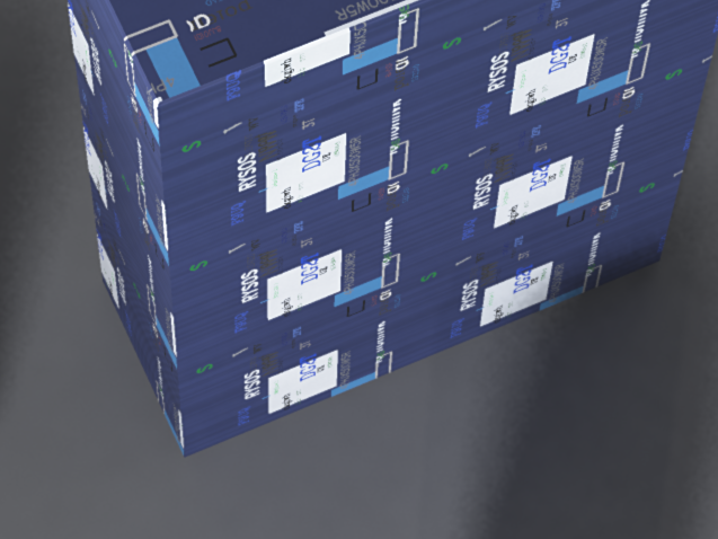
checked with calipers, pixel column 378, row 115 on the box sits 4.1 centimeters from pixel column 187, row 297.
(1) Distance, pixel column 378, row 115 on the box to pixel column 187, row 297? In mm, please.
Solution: 41 mm
